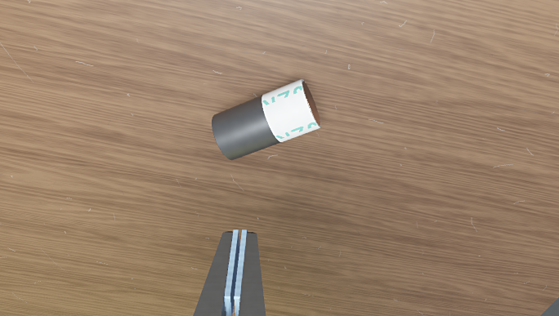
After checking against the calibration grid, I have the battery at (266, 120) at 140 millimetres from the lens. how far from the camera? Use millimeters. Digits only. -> 140
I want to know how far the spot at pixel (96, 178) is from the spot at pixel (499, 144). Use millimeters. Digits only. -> 181
